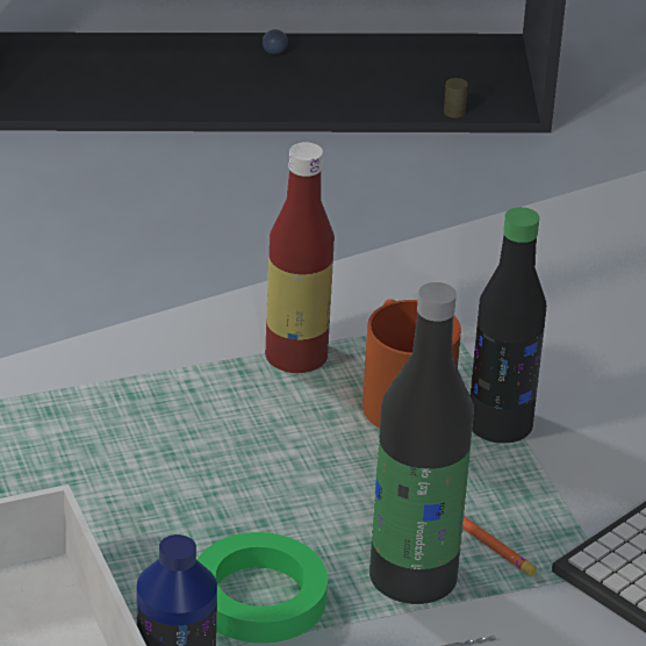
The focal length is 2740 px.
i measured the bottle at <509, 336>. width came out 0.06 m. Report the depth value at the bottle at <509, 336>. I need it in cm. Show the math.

True span ≈ 6.0 cm (from the question)
Endpoints: (478, 321), (544, 328)
Span in the image = √((544 - 478)² + (328 - 321)²) = 66 px
Distance from the camera = focal length × true span / span in the image = 2740 × 6.0 / 66 = 249.1 cm
